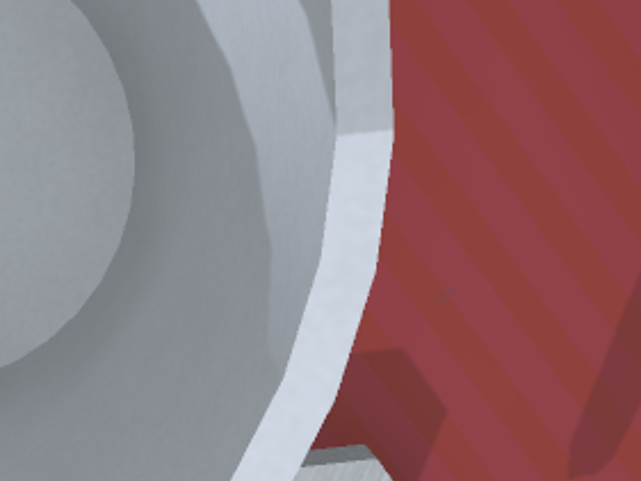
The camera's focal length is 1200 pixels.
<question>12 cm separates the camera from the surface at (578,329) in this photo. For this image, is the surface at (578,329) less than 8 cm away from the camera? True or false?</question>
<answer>false</answer>
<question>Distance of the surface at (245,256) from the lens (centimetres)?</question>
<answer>6 cm</answer>
